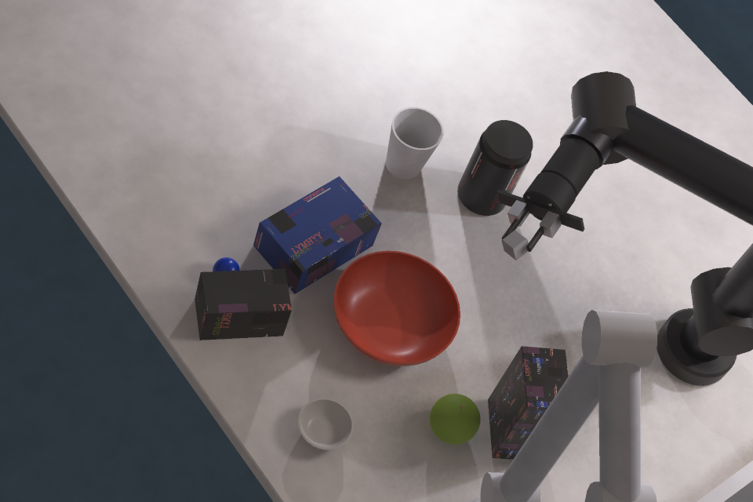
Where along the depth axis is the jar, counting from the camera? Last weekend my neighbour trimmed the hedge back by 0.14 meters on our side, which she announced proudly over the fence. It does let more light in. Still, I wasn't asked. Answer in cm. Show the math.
Real size ≈ 8.1 cm
Edge pixels: (471, 155), (519, 179)
Apparent size = √((519 - 471)² + (179 - 155)²) = 54 px
Focal length ≈ 1460 px
Depth = focal length × real size / apparent size = 1460 × 8.1 / 54 = 219.0 cm
